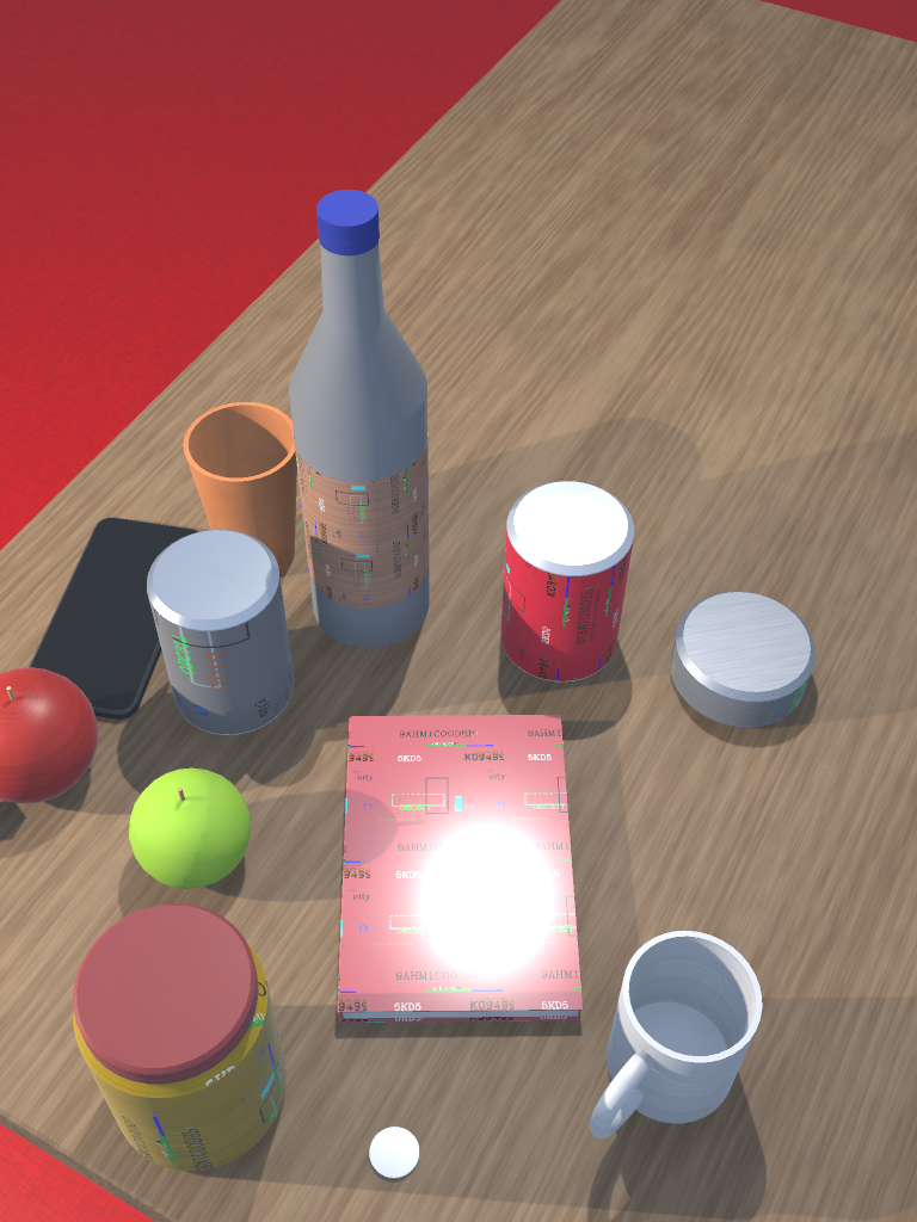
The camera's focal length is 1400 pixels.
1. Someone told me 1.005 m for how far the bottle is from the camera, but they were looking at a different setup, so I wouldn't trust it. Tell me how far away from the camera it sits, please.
Maybe 0.75 m.
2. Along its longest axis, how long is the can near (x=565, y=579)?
Maybe 0.126 m.
